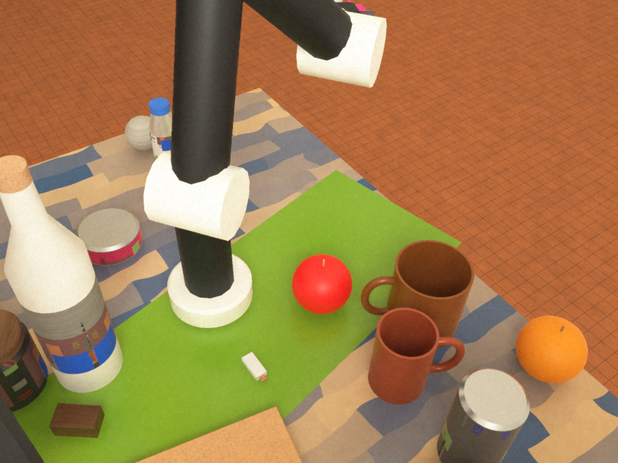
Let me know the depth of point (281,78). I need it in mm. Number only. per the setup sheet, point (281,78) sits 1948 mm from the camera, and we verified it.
1948
